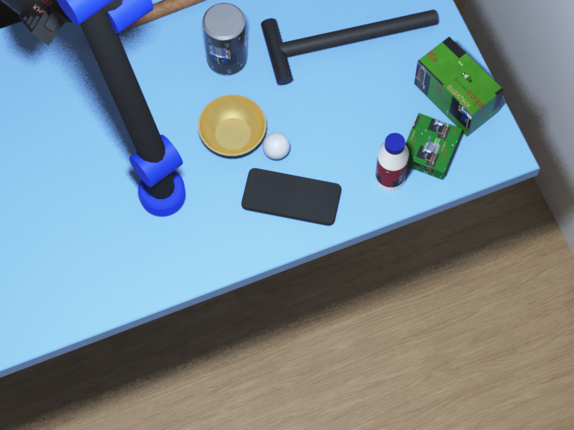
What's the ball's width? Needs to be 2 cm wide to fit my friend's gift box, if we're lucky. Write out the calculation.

Distance ≈ 234.8 cm
Edge pixels: (262, 145), (289, 145)
Apparent size = 289 - 262 = 27 px
Focal length ≈ 1520 px
Physical size = distance * apparent size / focal length = 234.8 * 27 / 1520 = 4.2 cm
